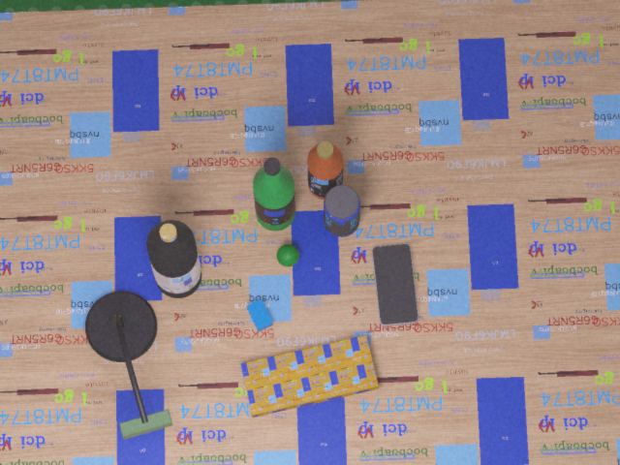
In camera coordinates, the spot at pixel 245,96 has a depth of 15.3 feet.
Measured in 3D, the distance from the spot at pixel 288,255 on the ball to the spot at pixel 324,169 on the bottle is 0.6 feet.
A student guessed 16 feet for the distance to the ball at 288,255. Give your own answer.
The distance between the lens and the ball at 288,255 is 14.8 feet.
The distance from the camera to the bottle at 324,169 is 14.5 feet.
